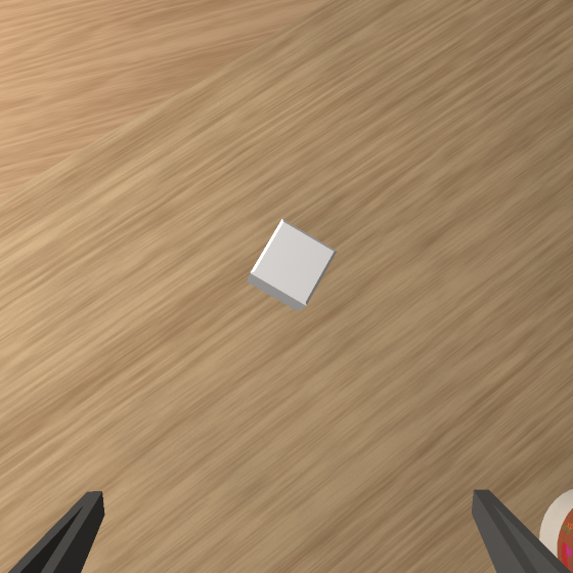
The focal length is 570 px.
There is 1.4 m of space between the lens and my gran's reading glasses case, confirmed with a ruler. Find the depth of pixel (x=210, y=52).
0.298 m
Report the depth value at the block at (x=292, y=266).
0.257 m
